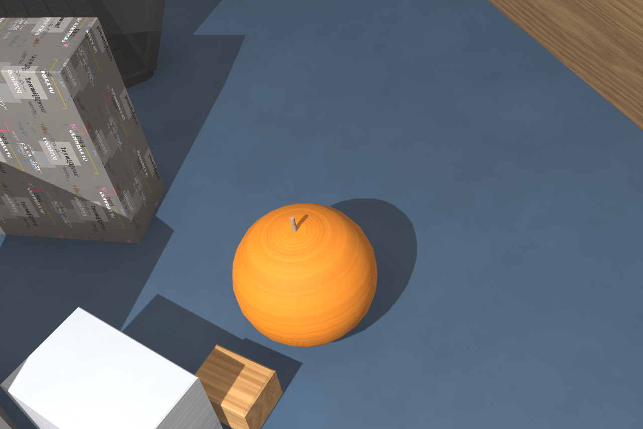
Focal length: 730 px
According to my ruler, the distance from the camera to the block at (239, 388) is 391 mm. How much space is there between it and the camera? 391 mm.
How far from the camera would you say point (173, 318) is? Approx. 462 mm.
